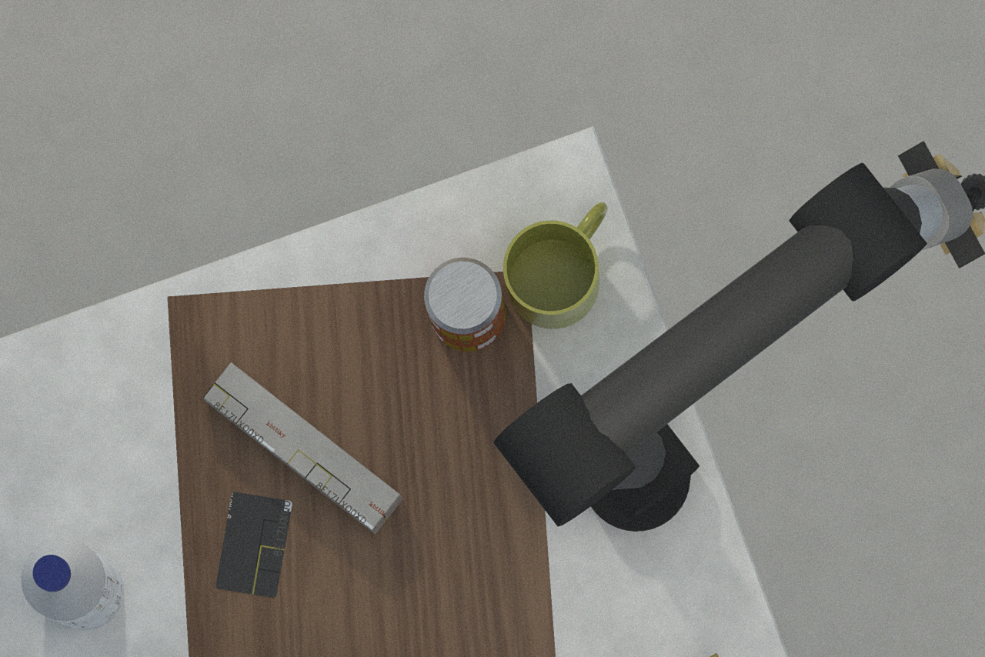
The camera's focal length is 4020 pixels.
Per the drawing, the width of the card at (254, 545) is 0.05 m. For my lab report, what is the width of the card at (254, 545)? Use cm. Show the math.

Physical size ~ 5.0 cm, as given
Answer: 5.0 cm
